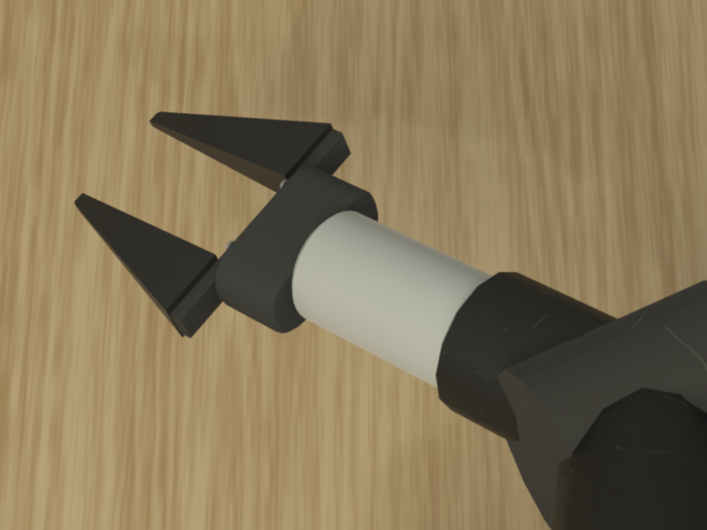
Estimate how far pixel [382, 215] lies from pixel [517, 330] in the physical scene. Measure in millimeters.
285 millimetres.

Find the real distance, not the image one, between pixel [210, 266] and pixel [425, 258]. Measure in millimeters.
94 millimetres.

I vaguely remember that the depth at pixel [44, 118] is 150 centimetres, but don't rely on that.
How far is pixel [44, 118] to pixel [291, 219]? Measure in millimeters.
269 millimetres.

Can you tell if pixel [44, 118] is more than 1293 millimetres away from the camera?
No.

